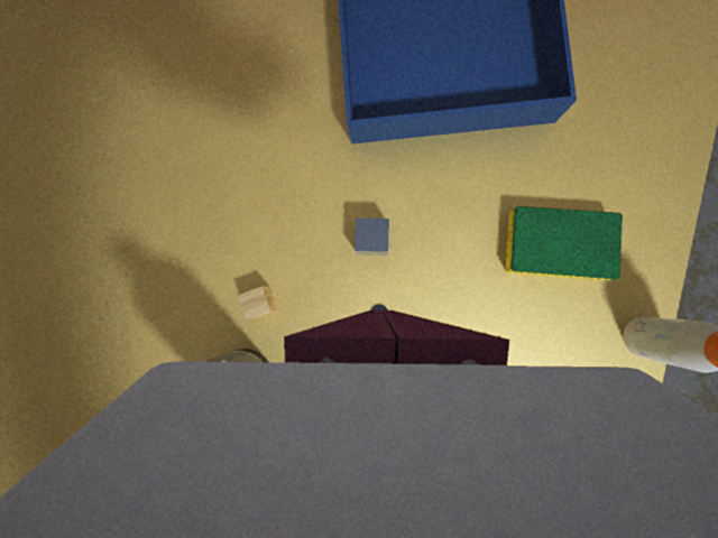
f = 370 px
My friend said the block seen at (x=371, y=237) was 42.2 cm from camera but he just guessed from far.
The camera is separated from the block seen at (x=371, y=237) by 38 cm.
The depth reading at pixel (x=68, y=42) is 46.4 cm.
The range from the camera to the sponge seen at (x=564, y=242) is 37.2 cm.
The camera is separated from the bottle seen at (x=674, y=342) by 31.6 cm.
